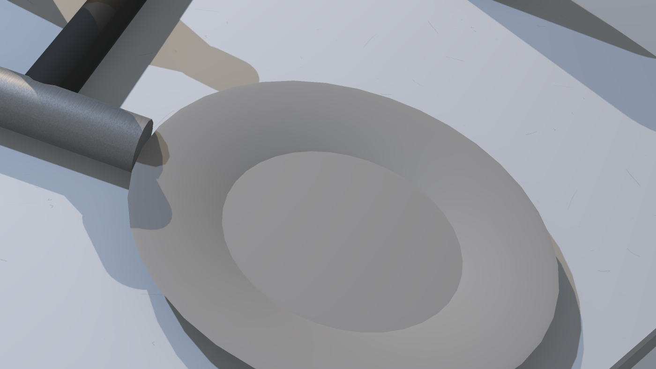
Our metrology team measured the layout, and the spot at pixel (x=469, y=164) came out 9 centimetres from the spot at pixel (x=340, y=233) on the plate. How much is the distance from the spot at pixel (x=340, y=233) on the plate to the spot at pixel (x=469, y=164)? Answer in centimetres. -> 9 centimetres
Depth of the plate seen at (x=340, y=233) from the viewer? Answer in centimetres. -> approx. 49.3 centimetres
